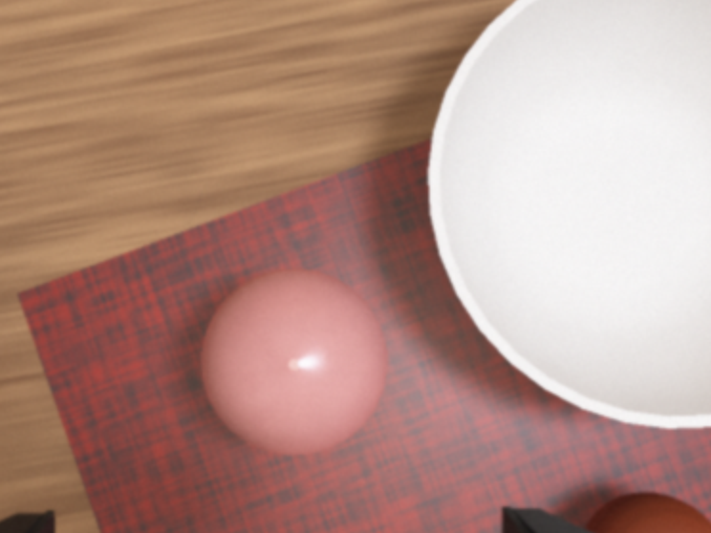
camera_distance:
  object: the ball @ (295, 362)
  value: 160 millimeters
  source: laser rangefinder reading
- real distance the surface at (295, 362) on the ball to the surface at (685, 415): 89 millimeters
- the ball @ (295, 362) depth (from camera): 160 millimeters
